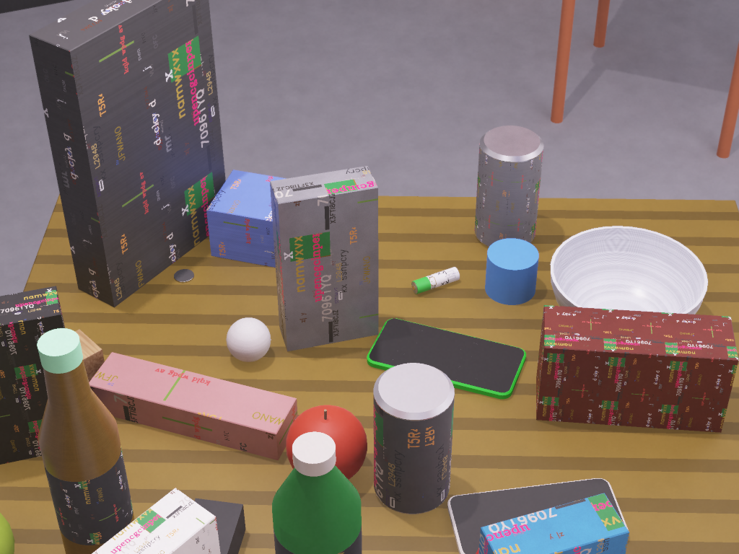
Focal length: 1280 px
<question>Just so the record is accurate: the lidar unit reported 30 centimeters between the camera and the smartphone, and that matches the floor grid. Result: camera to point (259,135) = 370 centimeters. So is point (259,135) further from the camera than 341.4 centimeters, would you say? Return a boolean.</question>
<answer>True</answer>
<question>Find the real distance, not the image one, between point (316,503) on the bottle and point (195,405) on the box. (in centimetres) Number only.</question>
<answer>36.4</answer>
